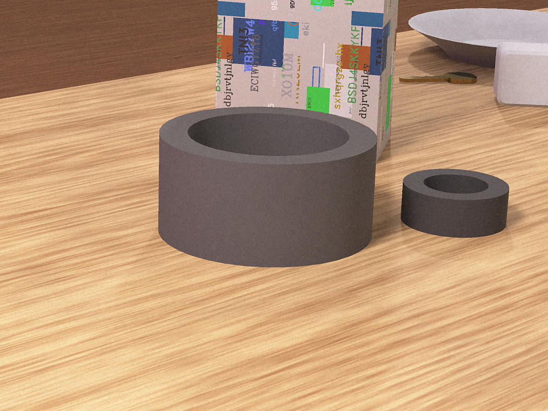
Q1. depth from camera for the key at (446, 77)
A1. 102.7 centimetres

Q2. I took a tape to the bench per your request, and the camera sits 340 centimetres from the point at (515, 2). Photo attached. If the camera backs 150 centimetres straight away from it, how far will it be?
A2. 490 centimetres

